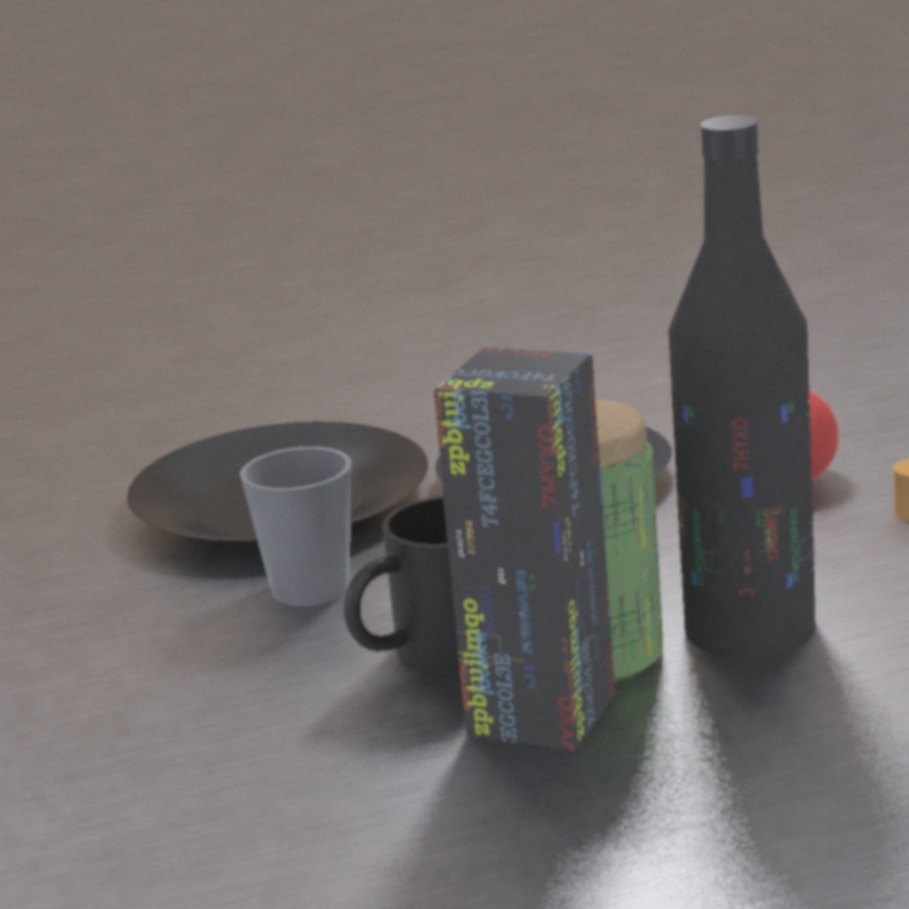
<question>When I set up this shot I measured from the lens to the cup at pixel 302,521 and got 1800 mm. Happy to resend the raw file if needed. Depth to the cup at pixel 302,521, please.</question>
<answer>1800 mm</answer>
